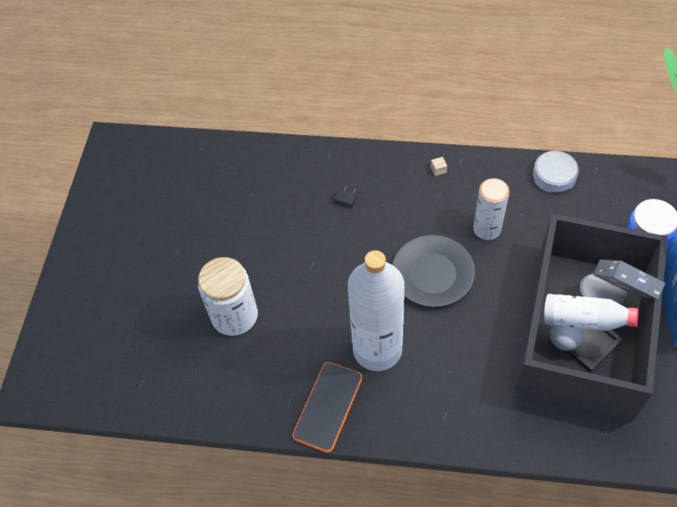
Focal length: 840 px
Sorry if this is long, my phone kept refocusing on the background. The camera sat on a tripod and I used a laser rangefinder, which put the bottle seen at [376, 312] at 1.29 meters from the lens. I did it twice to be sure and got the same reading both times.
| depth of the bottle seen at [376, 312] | 1.29 meters. |
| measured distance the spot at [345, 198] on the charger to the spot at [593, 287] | 0.5 meters. |
